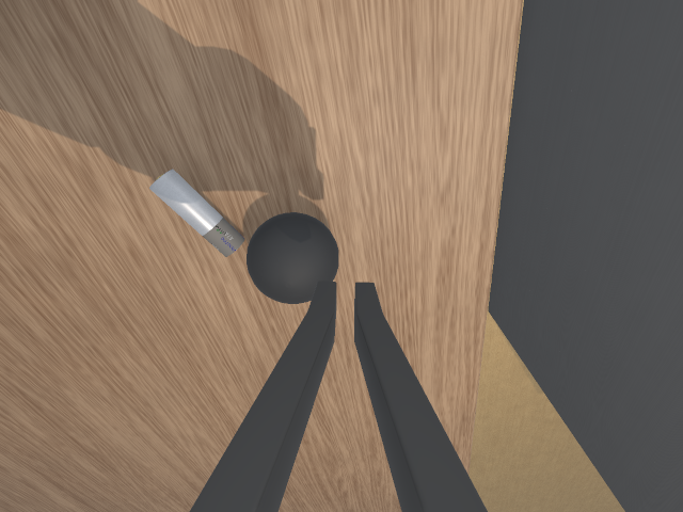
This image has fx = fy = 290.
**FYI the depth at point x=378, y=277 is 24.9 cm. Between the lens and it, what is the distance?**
24.9 cm

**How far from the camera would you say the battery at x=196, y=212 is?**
19.5 cm

